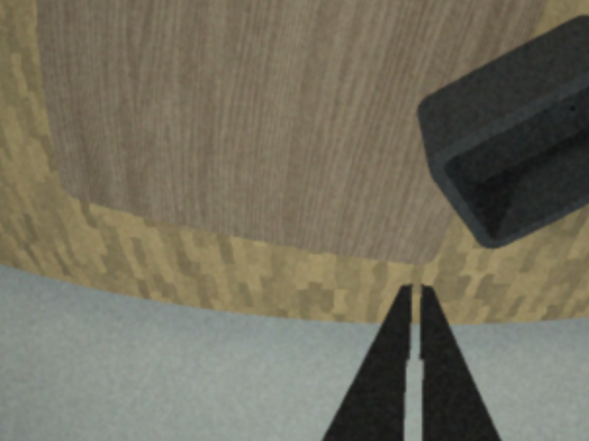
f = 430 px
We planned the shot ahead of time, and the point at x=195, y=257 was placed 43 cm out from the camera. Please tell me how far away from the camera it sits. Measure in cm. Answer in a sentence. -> Along the camera's viewing axis, the point at x=195, y=257 is 43 cm out.
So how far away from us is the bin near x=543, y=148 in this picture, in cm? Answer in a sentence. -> Along the camera's viewing axis, the bin near x=543, y=148 is 29 cm out.
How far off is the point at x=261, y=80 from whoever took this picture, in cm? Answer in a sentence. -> The point at x=261, y=80 sits 29.1 cm from the camera.
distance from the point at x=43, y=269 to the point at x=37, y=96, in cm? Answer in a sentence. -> The 3D distance between the point at x=43, y=269 and the point at x=37, y=96 comes to 25.6 cm.
